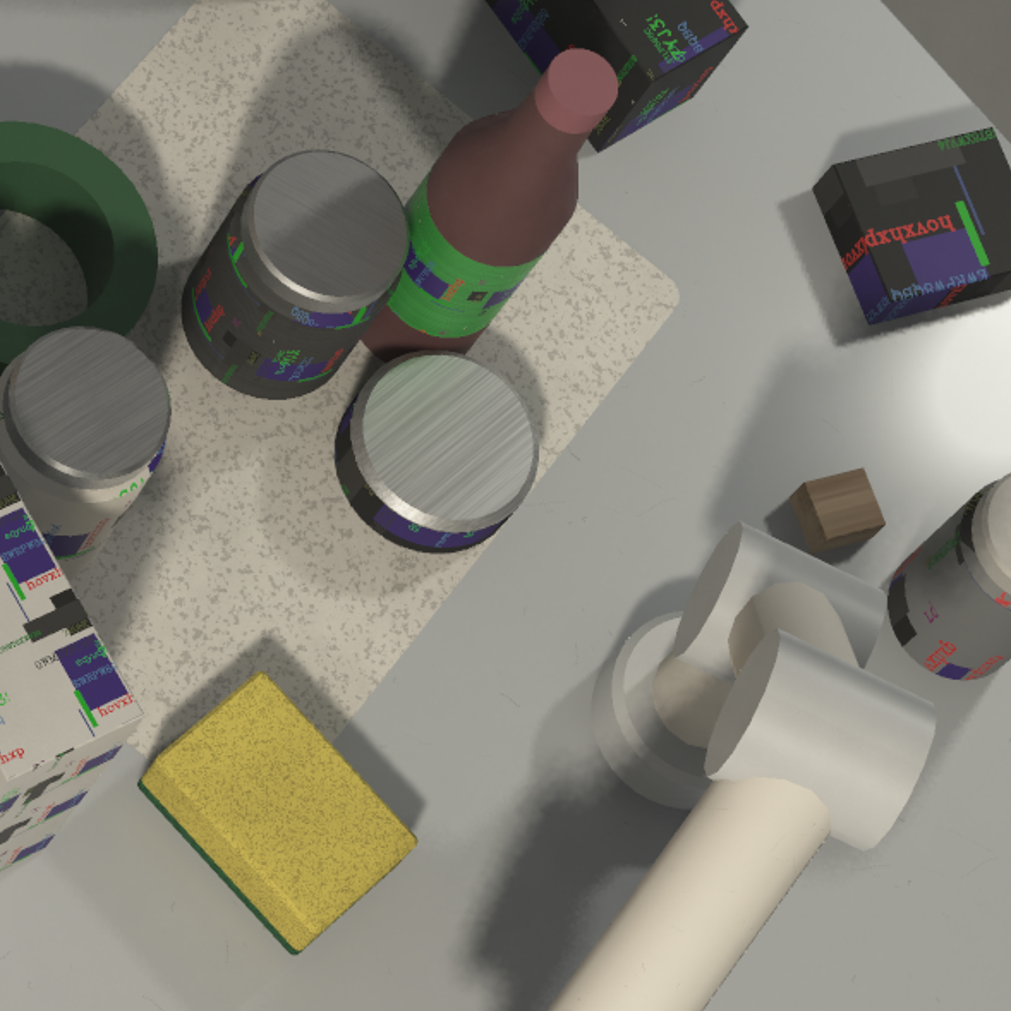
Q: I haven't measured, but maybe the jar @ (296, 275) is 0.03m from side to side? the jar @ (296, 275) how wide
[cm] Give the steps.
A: Distance ≈ 206.6 cm
Edges: (221, 224), (370, 323)
Size in the image = √((370 - 221)² + (323 - 224)²) = 179 px
Focal length ≈ 4920 px
Physical size = distance × size in the image / focal length = 206.6 × 179 / 4920 = 7.5 cm
